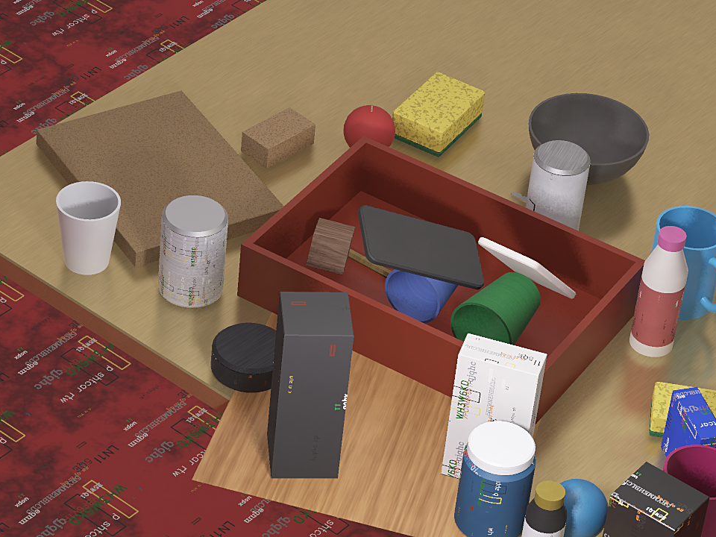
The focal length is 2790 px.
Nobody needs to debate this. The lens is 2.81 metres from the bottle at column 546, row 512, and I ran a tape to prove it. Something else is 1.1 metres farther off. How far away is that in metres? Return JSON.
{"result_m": 3.91}
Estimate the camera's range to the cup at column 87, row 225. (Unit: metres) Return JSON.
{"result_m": 3.11}
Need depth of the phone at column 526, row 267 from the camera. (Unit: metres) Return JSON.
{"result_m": 3.01}
